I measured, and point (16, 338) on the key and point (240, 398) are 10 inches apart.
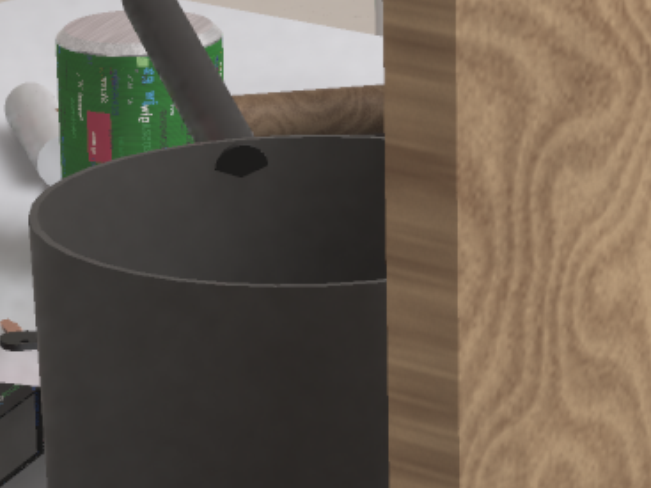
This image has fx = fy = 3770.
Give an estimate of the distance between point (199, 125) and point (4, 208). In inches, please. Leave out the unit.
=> 10.2
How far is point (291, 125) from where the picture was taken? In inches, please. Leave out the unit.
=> 59.6
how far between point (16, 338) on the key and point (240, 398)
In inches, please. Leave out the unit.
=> 10
